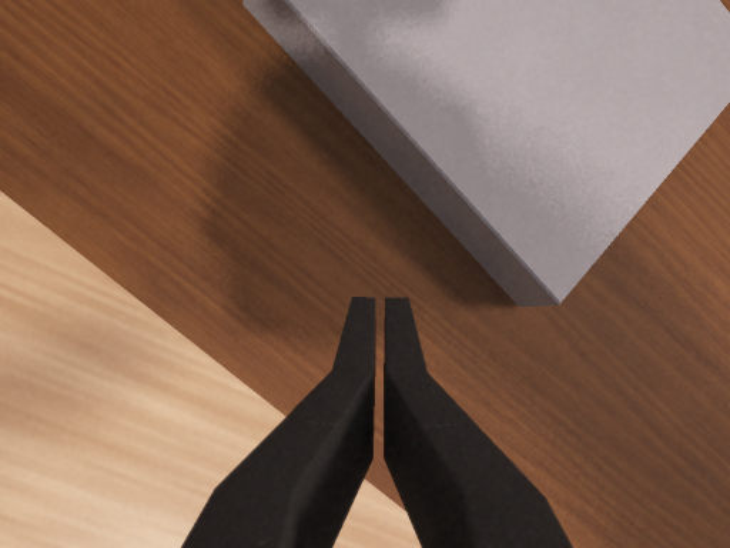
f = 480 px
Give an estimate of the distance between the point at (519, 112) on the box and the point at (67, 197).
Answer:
15 centimeters.
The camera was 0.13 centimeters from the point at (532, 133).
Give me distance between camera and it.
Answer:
It looks closer to 16.4 centimeters, so I'd double-check that 0.13 centimeters.
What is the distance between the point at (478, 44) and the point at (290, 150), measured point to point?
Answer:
7.3 centimeters.
